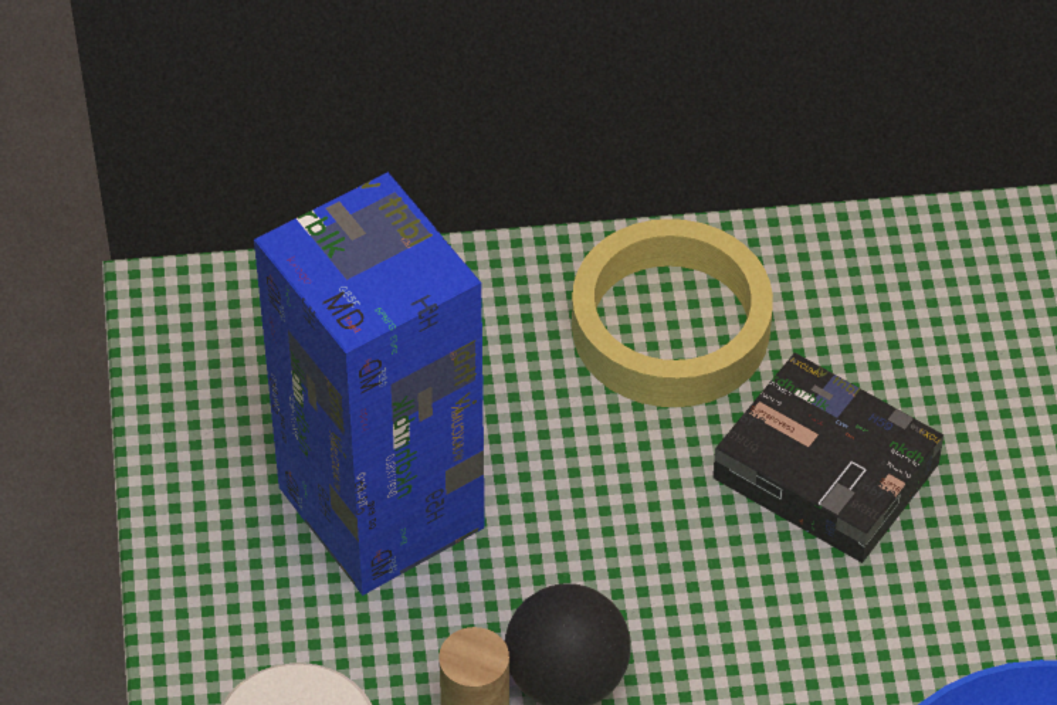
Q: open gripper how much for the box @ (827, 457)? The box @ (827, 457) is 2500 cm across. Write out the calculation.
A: 2500 cm can't be right, so I'll go by the picture.
Distance: about 160.5 cm
Endpoints: (746, 410), (908, 502)
Span in pixels = sqrt((908 - 746)^2 + (502 - 410)^2) = 186 px
Focal length: about 3420 px
Physical span = distance * span in pixels / focal length = 160.5 * 186 / 3420 = 8.7 cm
